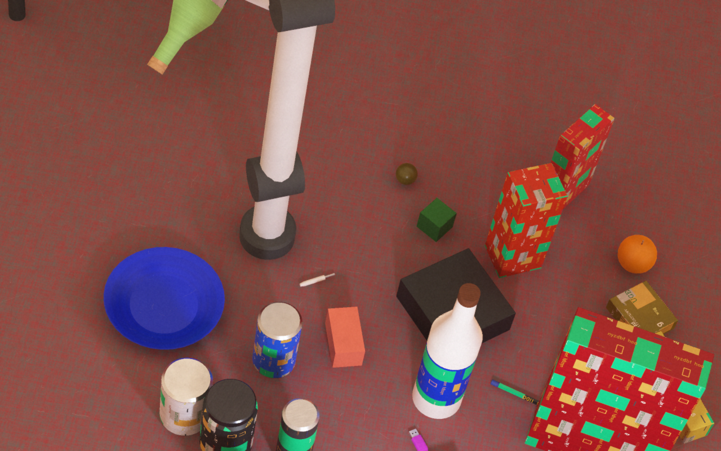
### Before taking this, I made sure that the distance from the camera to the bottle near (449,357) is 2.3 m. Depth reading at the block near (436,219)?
It's 2.57 m away.

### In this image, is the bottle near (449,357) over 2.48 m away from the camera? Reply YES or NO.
NO

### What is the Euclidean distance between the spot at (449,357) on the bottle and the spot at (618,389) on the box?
It comes to 0.22 m.

